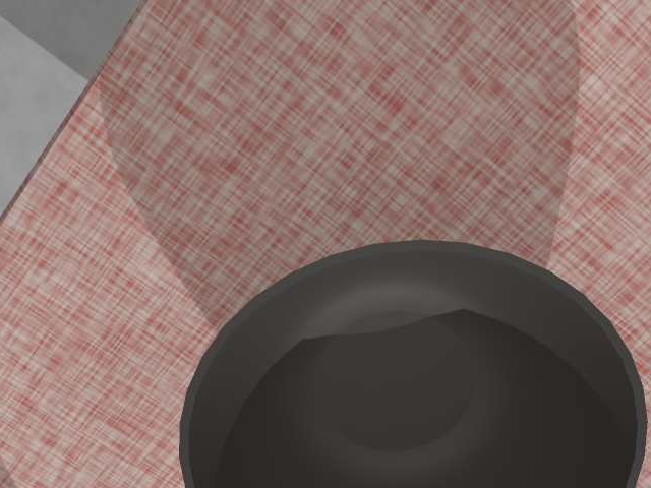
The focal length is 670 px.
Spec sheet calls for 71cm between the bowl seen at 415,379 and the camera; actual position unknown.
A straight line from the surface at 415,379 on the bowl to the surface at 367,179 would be 8cm long.
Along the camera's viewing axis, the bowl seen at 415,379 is 25cm out.
